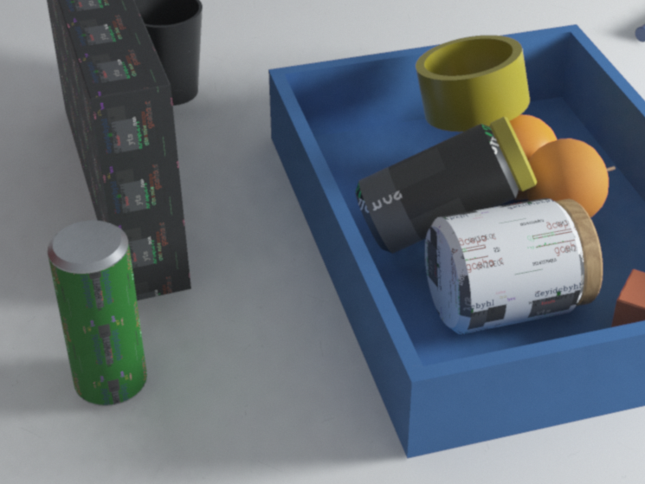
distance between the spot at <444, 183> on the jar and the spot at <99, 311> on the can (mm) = 282
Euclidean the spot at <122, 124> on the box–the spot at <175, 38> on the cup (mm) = 286
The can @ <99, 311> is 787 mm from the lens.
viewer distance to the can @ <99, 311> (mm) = 787
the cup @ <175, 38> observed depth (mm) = 1097
